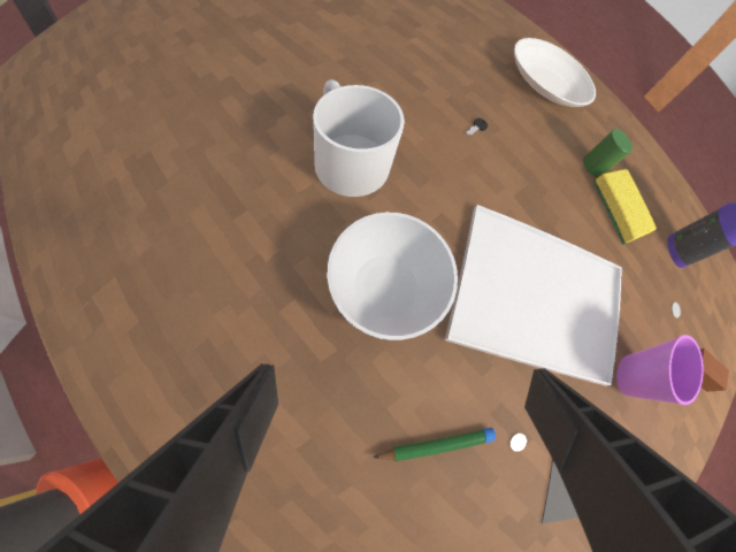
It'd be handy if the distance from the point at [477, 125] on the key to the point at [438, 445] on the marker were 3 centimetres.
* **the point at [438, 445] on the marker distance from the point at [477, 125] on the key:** 37 centimetres
